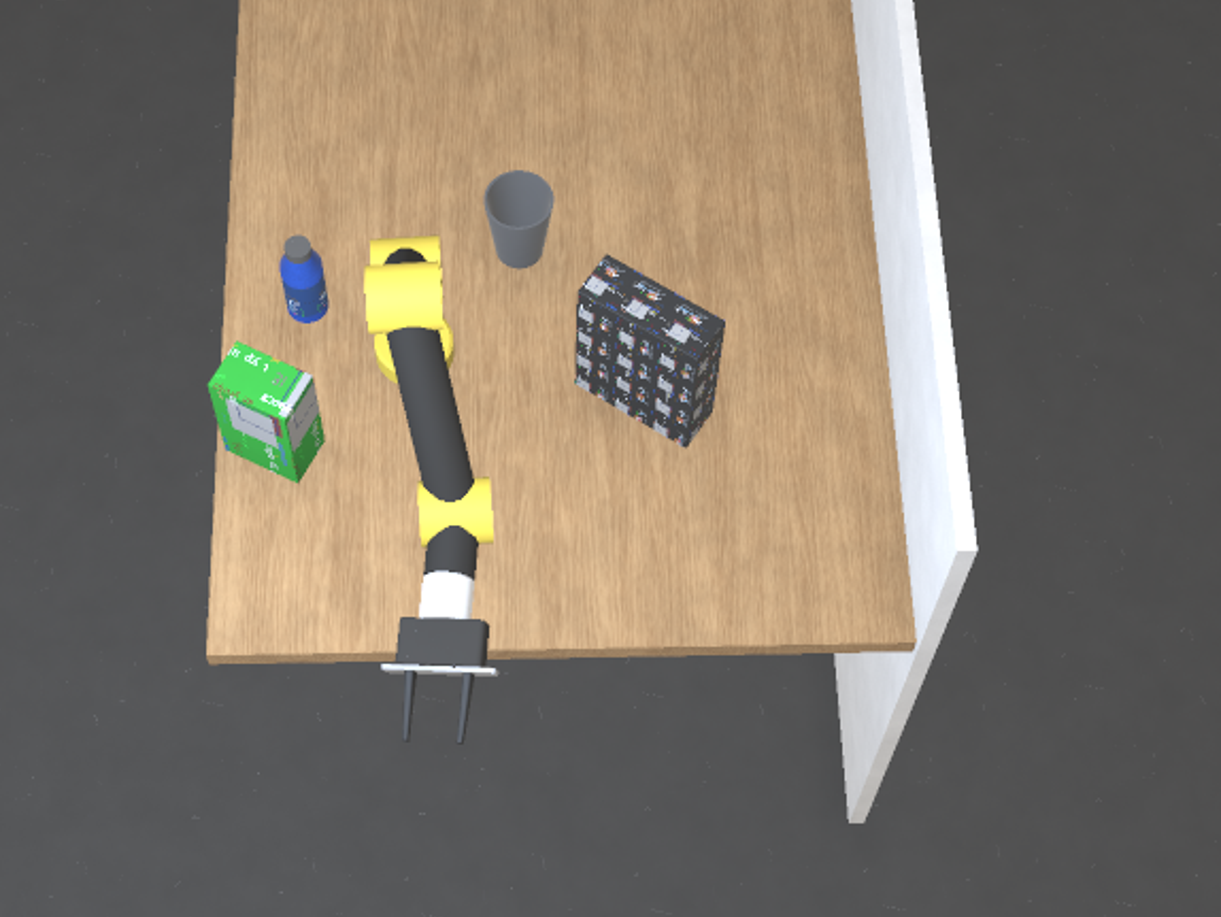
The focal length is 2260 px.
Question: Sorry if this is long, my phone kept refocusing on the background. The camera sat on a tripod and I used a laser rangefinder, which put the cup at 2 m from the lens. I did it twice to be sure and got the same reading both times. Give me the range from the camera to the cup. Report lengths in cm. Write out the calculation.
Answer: Depth ≈ 200.0 cm (as stated)
There's nothing to calculate: the depth is 200.0 cm.
